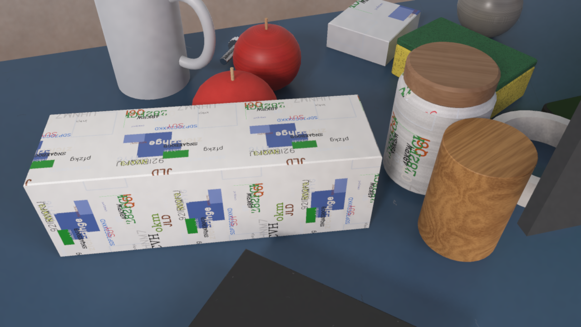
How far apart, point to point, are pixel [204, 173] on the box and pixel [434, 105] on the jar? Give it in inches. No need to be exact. 6 inches
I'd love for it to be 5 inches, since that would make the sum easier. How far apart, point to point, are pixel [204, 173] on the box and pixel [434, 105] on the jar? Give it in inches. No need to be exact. 6 inches
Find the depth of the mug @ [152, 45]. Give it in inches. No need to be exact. 16 inches
